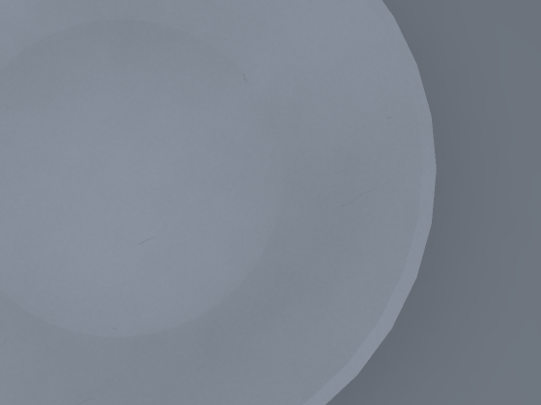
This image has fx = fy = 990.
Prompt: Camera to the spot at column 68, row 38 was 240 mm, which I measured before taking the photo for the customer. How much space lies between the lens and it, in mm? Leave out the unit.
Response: 240

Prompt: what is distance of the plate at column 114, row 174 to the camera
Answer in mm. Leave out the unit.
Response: 234

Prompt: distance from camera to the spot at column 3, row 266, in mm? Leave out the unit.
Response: 226

